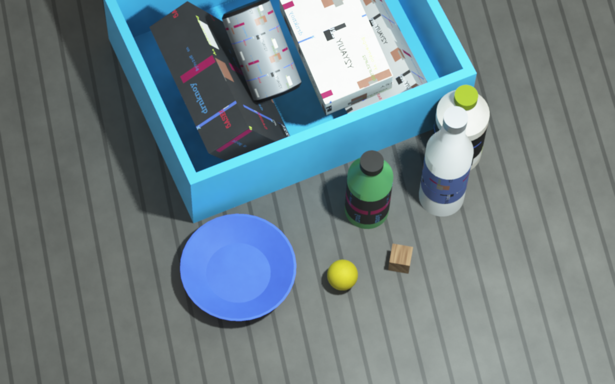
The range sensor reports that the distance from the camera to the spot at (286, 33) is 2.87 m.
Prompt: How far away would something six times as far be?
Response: 17.22 m

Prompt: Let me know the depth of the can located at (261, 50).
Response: 2.67 m

